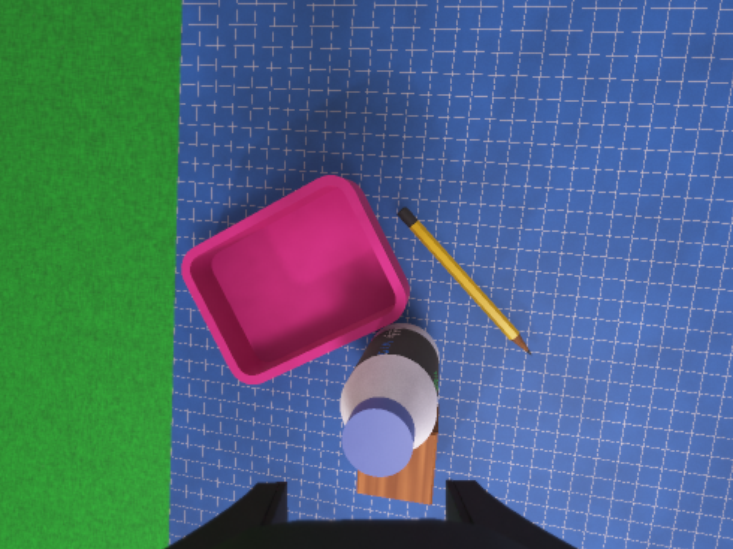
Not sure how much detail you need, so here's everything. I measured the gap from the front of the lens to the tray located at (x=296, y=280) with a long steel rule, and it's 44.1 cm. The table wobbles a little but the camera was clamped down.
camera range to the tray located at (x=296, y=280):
44.1 cm.
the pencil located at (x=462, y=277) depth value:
41 cm.
